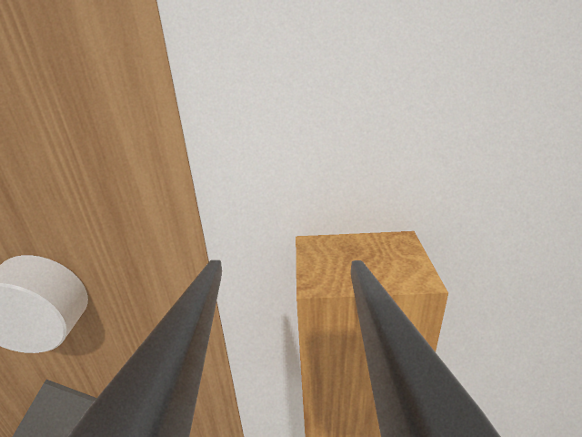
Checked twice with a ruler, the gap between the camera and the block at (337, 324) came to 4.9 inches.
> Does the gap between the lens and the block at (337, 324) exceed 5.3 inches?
No.
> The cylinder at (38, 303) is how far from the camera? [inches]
5.6
